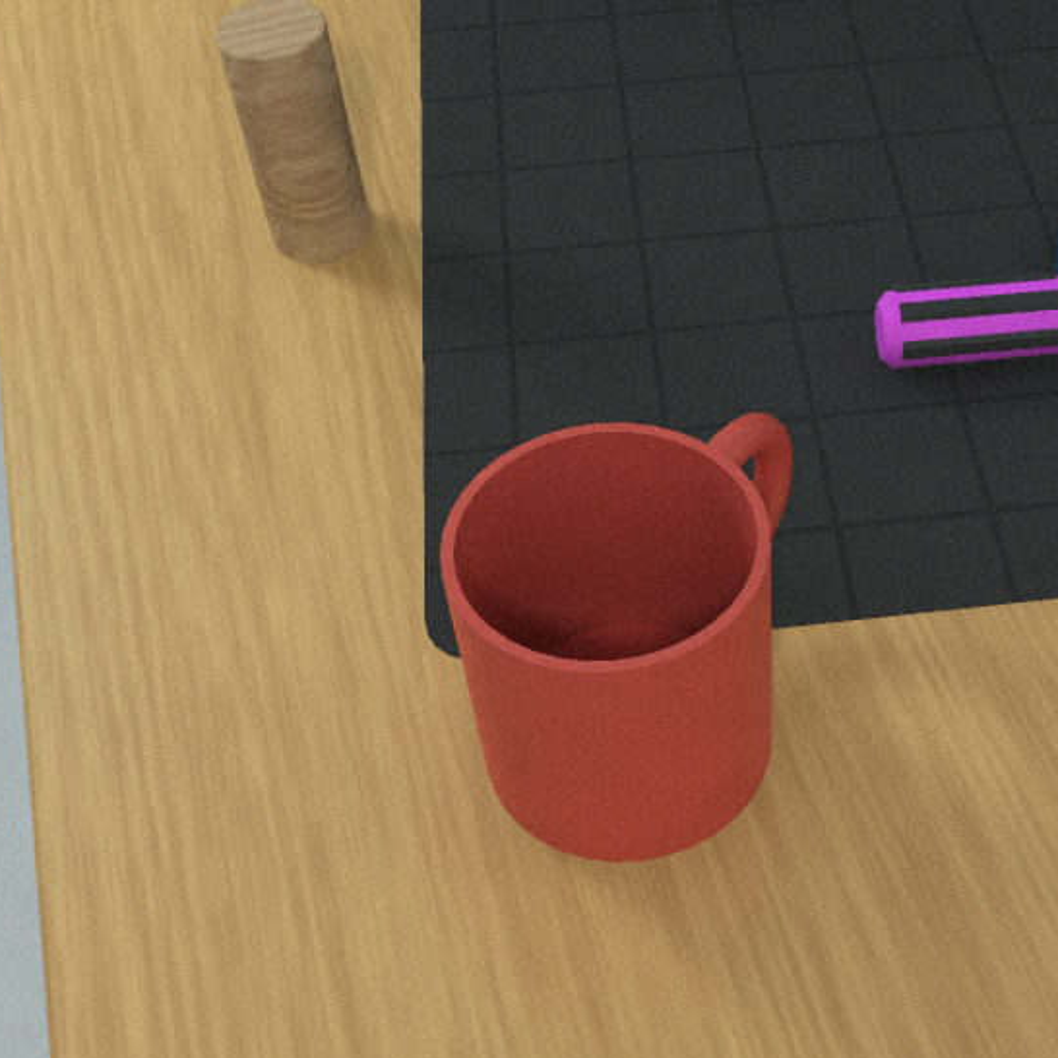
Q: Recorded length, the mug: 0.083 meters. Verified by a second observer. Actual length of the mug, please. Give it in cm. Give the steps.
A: Physical size = 8.3 cm (your figure)
So the length is 8.3 cm.
